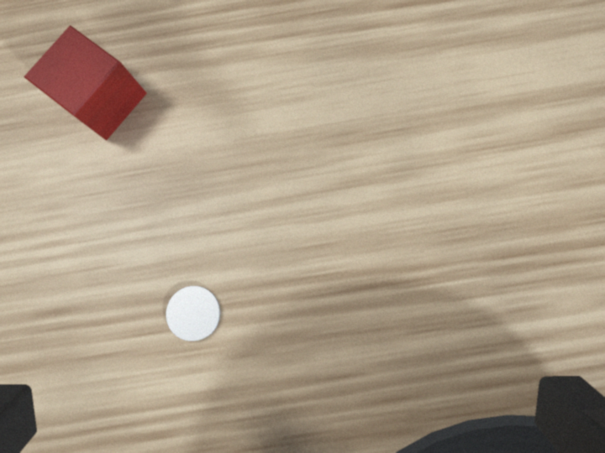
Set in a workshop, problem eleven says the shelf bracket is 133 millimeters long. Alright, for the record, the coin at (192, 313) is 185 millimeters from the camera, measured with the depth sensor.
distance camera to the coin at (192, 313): 185 millimeters
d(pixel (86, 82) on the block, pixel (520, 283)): 184 millimeters
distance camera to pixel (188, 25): 211 millimeters
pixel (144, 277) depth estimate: 191 millimeters
